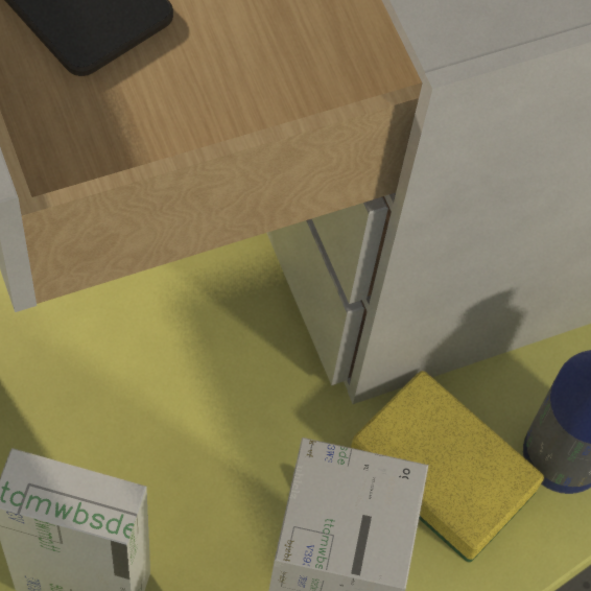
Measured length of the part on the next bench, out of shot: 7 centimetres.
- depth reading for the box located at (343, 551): 91 centimetres
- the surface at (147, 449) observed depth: 114 centimetres
